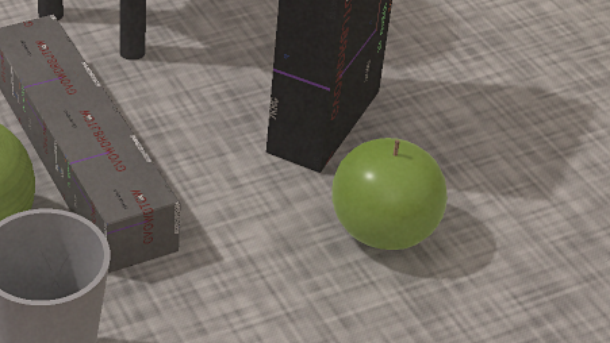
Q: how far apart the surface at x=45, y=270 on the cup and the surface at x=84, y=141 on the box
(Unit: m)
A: 0.111 meters
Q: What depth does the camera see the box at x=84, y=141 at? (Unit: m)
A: 0.825 meters
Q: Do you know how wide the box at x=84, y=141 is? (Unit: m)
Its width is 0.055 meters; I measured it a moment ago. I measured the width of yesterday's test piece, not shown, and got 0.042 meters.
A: 0.055 meters
